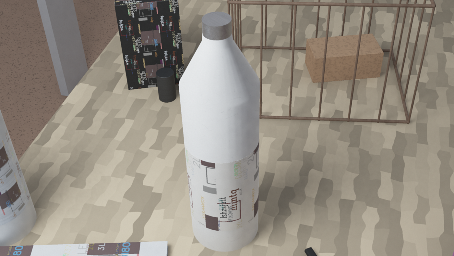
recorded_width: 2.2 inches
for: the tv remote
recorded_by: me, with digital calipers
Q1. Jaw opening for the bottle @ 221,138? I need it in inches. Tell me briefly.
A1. Just about 3.3 inches.

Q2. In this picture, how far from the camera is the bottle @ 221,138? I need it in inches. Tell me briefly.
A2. 24.6 inches or so.

